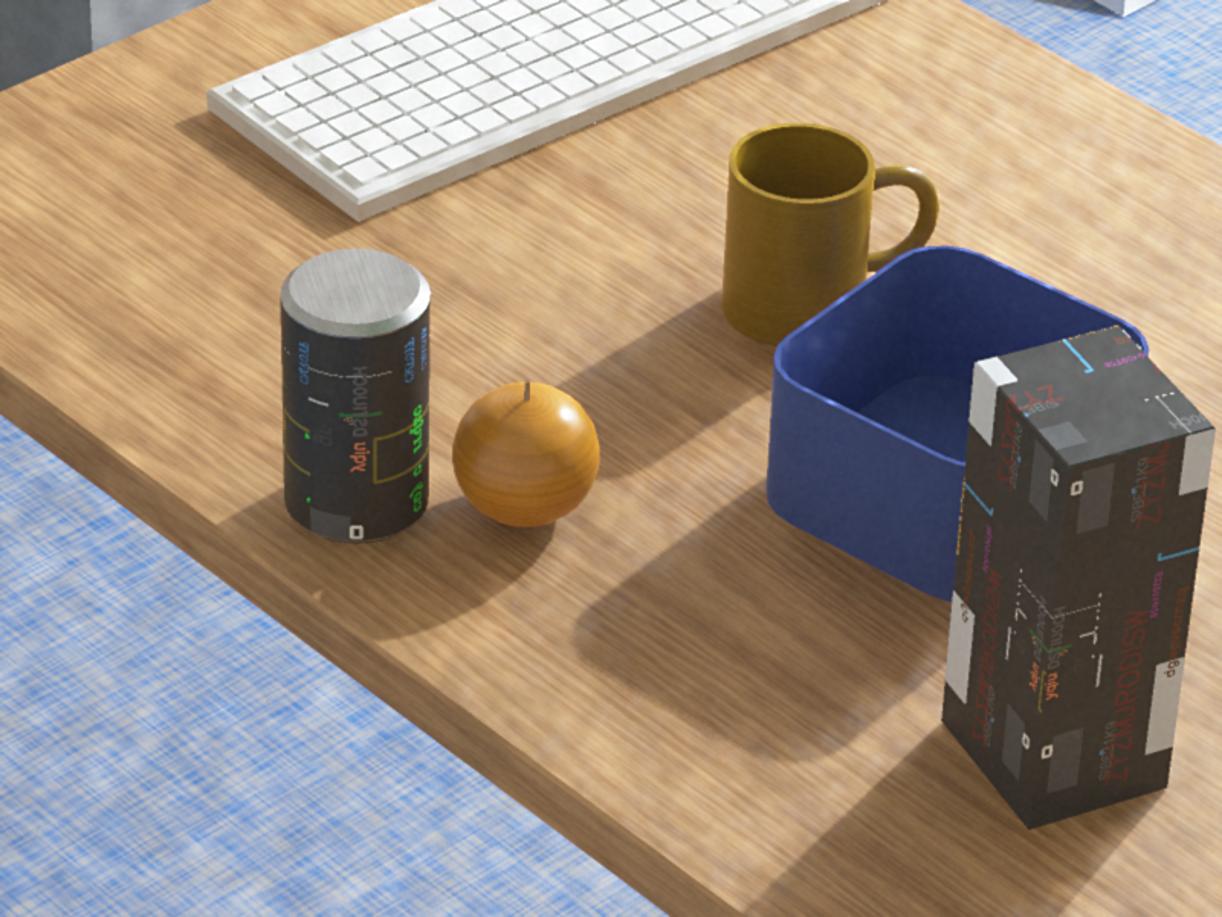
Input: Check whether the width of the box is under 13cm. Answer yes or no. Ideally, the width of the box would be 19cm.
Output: Yes.
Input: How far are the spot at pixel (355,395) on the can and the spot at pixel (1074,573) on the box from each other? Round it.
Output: 35cm.
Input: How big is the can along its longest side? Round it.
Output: 13cm.
